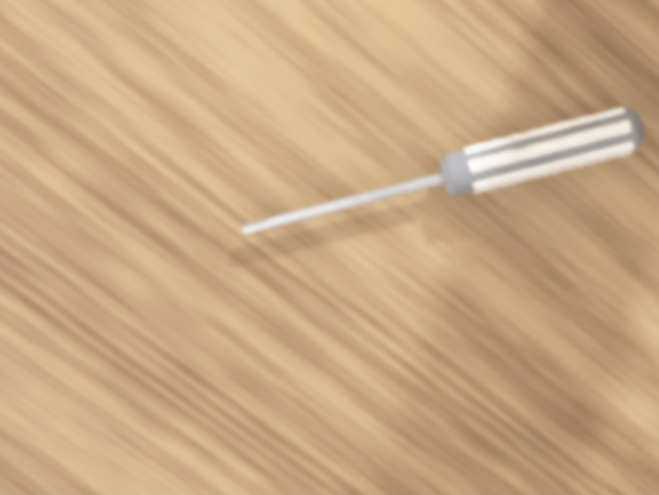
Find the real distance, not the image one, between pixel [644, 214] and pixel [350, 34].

12.9 centimeters.

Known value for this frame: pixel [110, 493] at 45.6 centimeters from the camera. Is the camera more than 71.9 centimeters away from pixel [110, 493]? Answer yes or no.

No.

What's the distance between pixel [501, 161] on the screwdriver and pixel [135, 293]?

15 centimeters.

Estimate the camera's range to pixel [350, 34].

40.1 centimeters.

